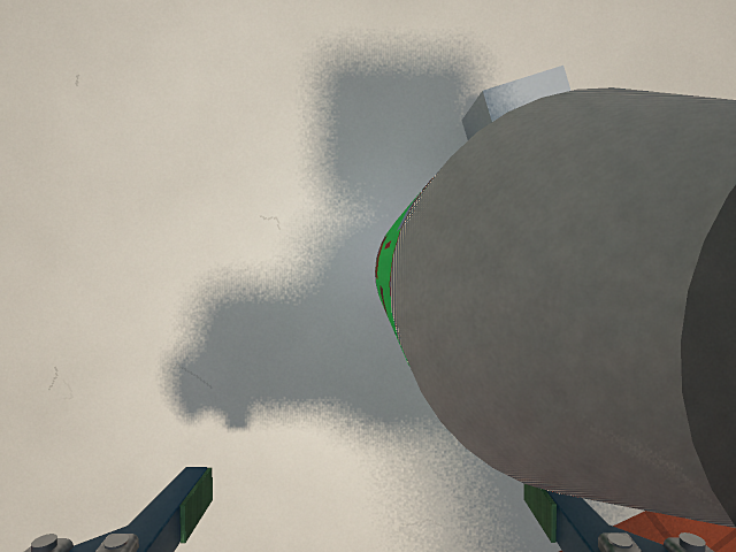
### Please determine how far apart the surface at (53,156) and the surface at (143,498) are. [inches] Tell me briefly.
About 5.2 in, straight-line.

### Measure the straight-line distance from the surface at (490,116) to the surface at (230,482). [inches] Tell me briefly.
The distance is about 6.3 in.

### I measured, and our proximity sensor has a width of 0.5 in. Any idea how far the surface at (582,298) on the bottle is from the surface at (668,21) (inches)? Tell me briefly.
Somewhere around 7.5 in.

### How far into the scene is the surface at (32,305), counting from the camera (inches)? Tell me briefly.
The surface at (32,305) sits about 6.7 in away.

